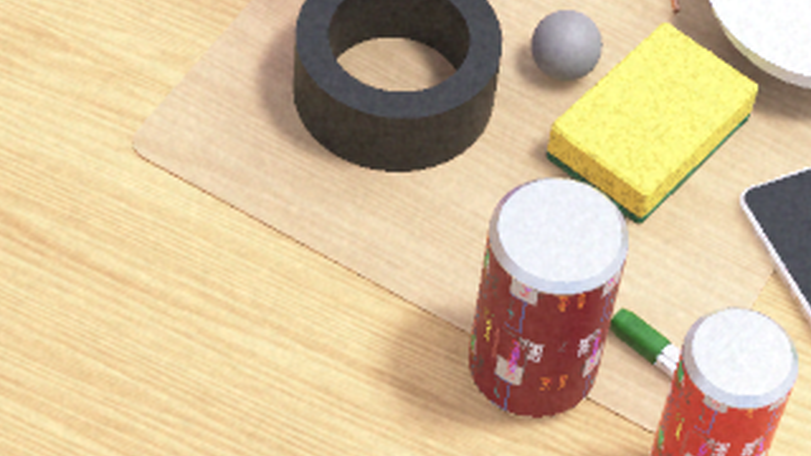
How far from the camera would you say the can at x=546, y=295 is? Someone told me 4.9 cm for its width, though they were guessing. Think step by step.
Actual span: about 6.3 cm
Opposite edges: (479, 286), (611, 308)
Span in the image = sqrt((611 - 479)^2 + (308 - 286)^2) = 134 px
Focal length: about 2280 px
Depth = focal length * actual span / span in the image = 2280 * 6.3 / 134 = 107.2 cm
